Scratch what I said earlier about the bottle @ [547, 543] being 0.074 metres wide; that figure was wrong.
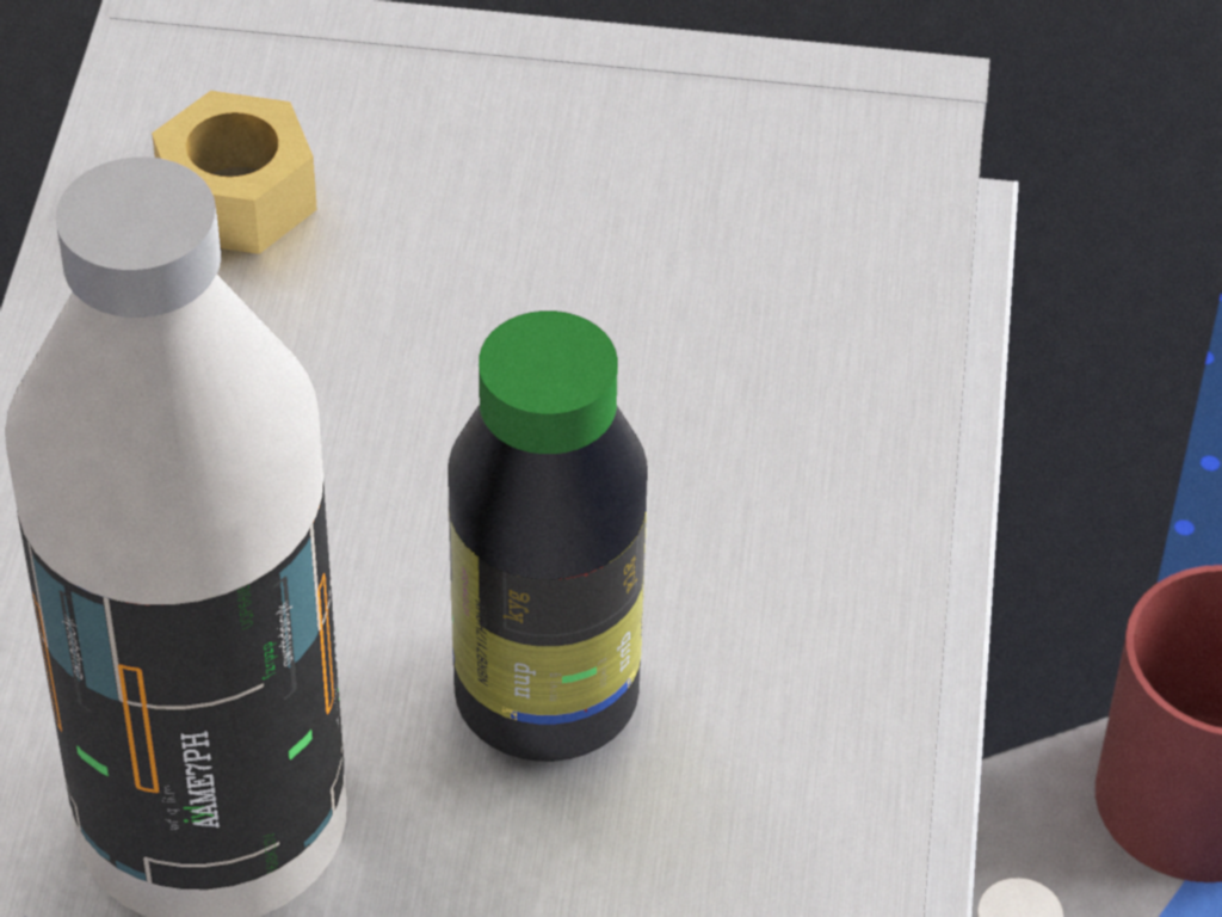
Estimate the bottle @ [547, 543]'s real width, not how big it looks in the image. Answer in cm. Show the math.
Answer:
Distance from the camera: about 75.8 cm
Edges: (449, 536), (645, 536)
Size in the image = 645 - 449 = 196 px
Focal length: about 3400 px
Physical size = distance from the camera * size in the image / focal length = 75.8 * 196 / 3400 = 4.4 cm
